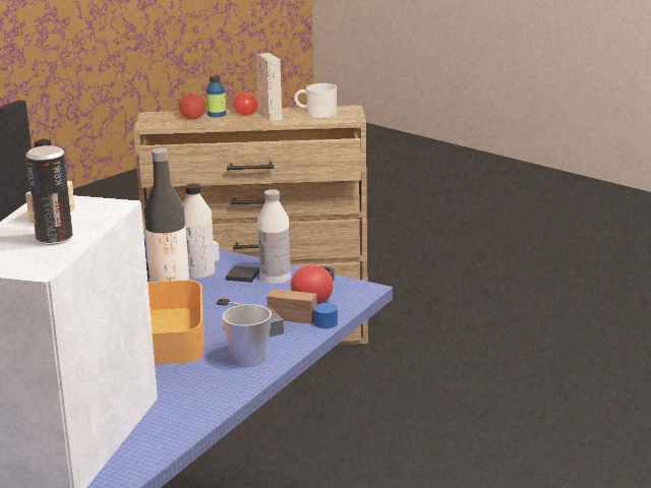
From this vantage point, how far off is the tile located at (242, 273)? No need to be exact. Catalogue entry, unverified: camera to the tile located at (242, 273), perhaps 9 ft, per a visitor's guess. 8 ft
